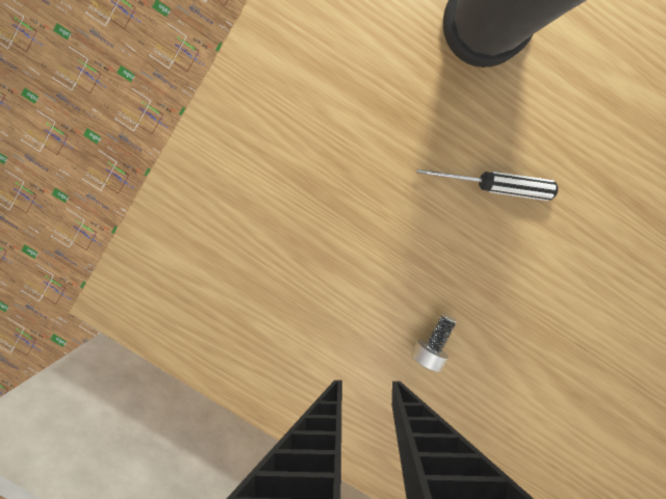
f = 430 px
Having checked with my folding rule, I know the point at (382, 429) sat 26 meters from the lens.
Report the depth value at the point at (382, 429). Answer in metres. I think there's been a mix-up: it looks like 0.521 meters, not 26 meters.
